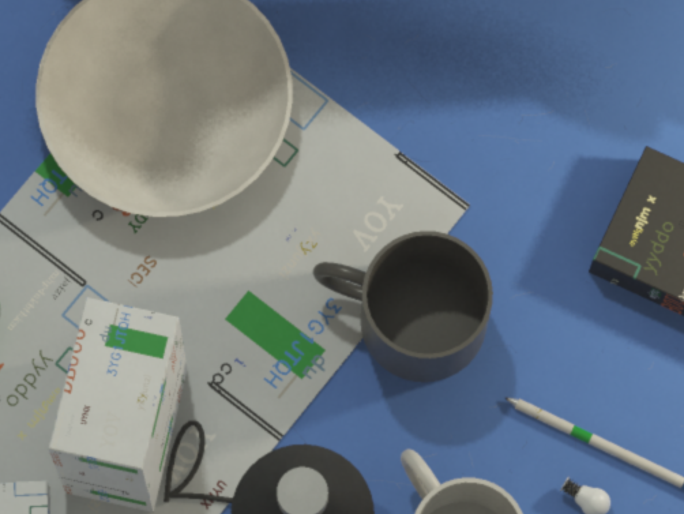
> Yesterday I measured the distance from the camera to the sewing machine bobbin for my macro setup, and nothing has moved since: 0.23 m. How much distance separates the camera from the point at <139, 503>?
Approximately 2.26 m.
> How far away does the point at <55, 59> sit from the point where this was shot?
Approximately 2.33 m.
